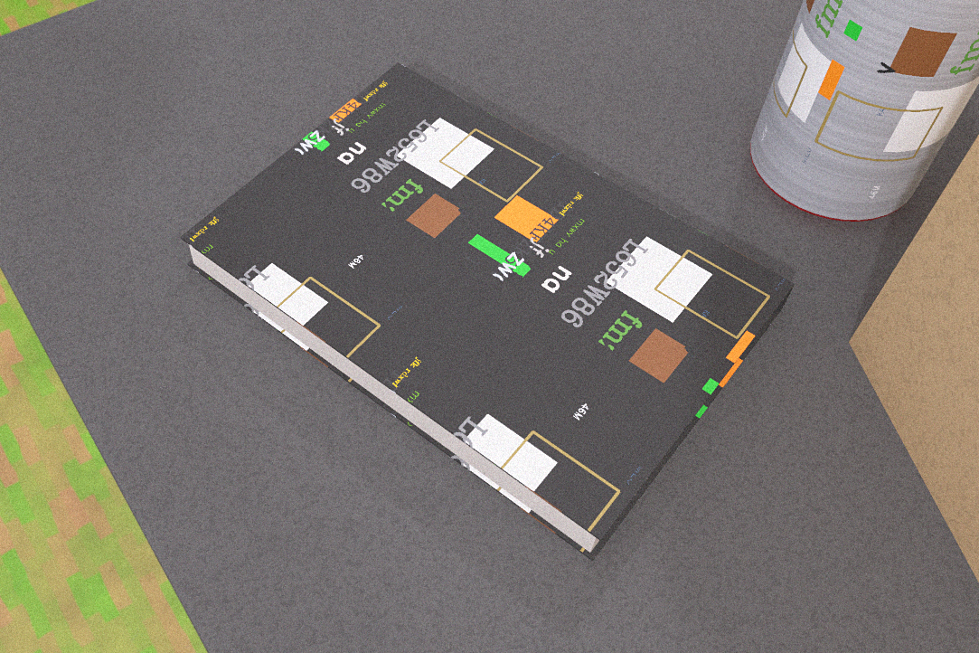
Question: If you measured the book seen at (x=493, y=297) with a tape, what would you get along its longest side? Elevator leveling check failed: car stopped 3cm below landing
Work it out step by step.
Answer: Distance ≈ 37.0 cm
Edge pixels: (304, 137), (695, 424)
Size in pixels = sqrt((695 - 304)^2 + (424 - 137)^2) = 485 px
Focal length ≈ 1030 px
True size = distance * size in pixels / focal length = 37.0 * 485 / 1030 = 17.4 cm
